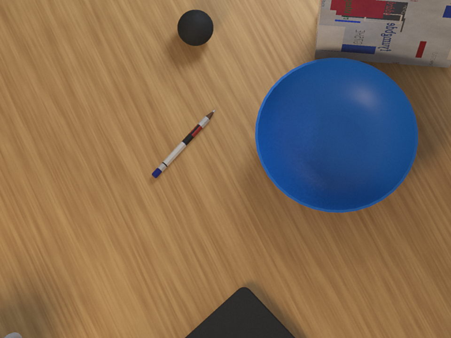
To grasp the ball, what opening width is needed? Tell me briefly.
Around 0.04 meters across.

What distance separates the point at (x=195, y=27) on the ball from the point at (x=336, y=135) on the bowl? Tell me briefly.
Around 0.21 meters.

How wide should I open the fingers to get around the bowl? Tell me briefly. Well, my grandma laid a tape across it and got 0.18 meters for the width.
Using the given value, 0.18 meters.

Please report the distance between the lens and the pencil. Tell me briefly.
It's 1.57 meters away.

